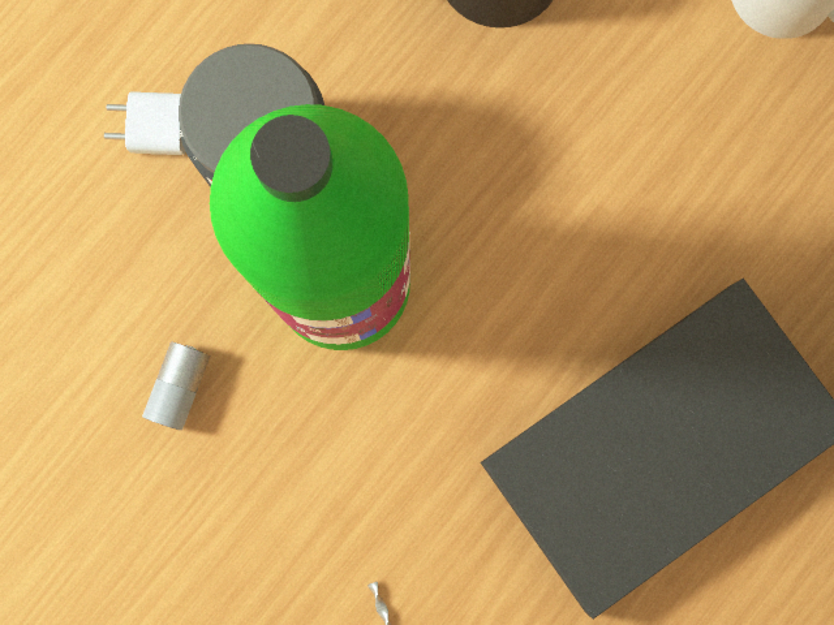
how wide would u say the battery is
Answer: 0.025m
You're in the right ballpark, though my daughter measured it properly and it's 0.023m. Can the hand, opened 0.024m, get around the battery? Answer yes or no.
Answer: Yes
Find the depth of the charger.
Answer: 0.663m
